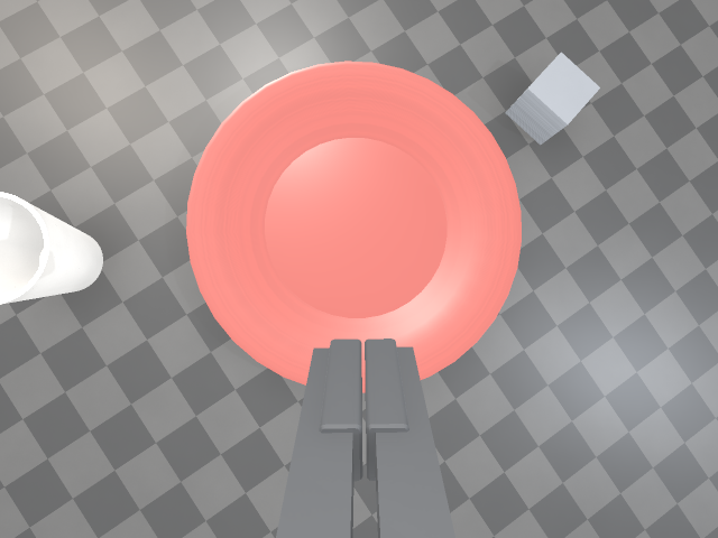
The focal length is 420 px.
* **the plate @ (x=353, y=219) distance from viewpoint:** 33.5 centimetres
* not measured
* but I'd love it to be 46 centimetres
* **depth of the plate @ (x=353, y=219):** 33.5 centimetres
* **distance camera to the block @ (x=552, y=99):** 31.7 centimetres
